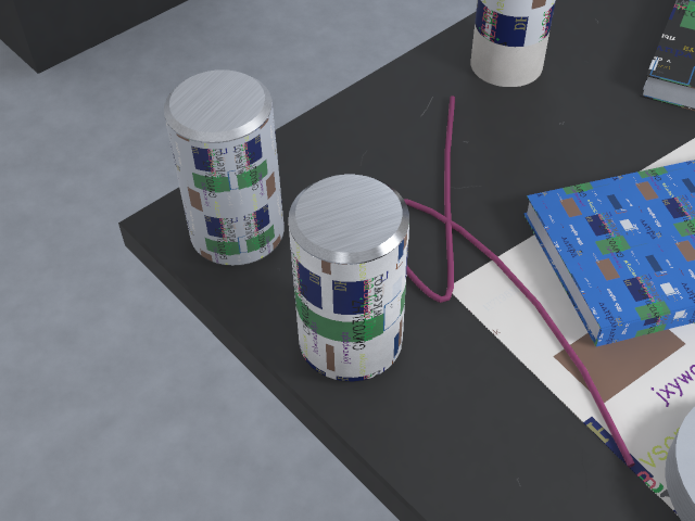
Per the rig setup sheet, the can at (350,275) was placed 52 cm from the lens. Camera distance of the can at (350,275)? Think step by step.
Distance ≈ 52.0 cm (your figure)
Answer: 52.0 cm
